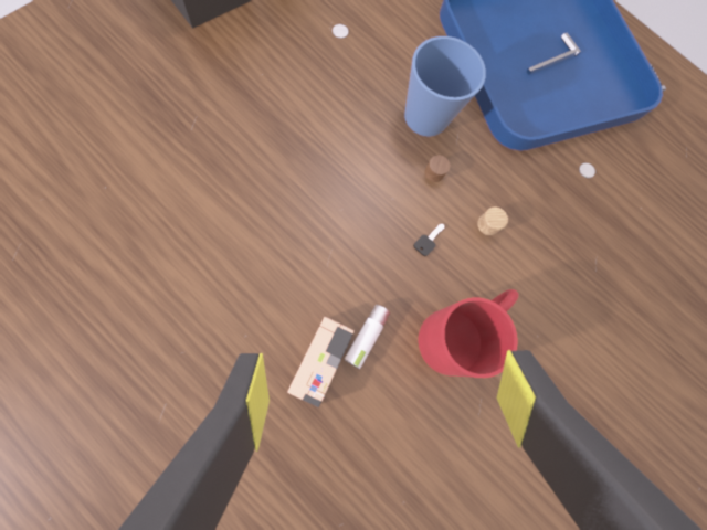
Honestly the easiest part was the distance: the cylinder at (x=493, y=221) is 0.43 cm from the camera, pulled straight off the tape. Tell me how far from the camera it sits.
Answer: That 0.43 cm doesn't fit this picture. I'd estimate 0.435 meters.
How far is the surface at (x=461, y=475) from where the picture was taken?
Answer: about 0.386 meters
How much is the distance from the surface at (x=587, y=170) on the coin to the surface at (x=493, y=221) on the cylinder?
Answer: about 0.164 meters
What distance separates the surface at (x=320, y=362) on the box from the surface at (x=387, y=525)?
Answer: about 0.165 meters
